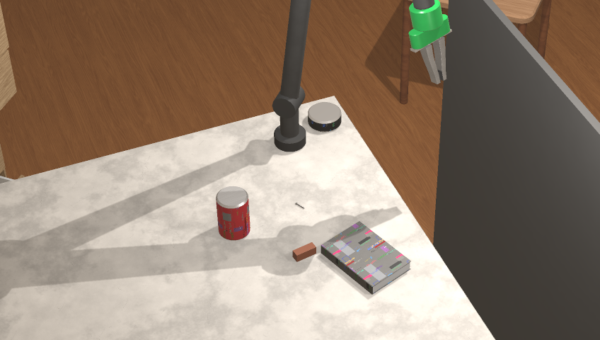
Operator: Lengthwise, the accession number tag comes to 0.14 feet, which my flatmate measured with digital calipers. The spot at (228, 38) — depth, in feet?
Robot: 16.2 feet
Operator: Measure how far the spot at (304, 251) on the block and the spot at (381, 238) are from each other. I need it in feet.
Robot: 0.6 feet
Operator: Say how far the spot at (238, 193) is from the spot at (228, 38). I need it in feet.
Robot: 6.4 feet
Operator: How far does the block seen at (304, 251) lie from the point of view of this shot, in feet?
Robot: 10.1 feet
